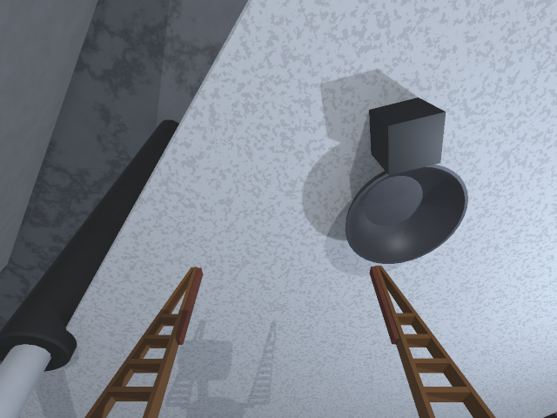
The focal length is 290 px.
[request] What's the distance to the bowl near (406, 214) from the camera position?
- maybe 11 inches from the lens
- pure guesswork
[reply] About 12.7 inches
